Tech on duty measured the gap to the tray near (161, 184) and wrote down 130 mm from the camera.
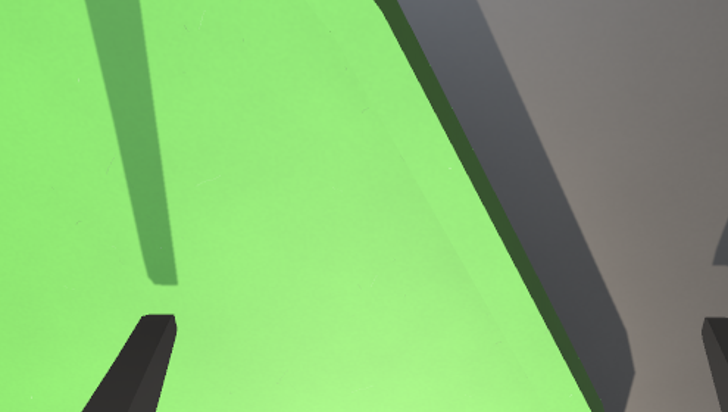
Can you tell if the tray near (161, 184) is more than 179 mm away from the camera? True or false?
false
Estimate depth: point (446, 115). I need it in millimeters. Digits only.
116
